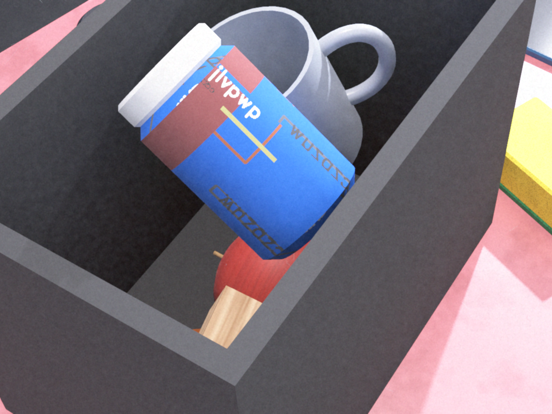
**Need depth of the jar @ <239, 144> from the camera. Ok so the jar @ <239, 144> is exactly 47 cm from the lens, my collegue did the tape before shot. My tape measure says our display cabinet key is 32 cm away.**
Depth: 47 cm.

